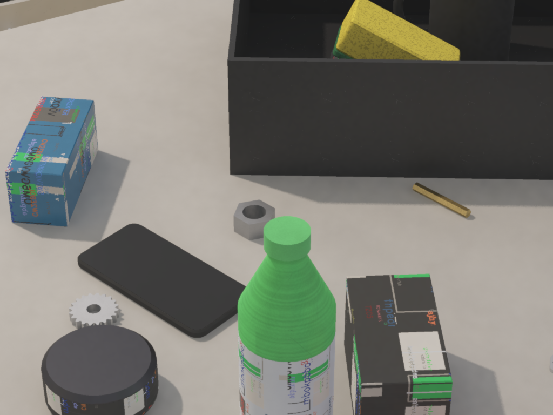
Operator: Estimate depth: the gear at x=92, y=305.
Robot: About 117.5 cm
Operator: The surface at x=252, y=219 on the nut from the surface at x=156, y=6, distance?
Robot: About 41.9 cm
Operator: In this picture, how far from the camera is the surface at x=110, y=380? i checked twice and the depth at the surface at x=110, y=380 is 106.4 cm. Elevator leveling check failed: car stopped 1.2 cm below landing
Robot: 106.4 cm
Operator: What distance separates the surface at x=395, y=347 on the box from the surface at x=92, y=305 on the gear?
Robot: About 26.8 cm
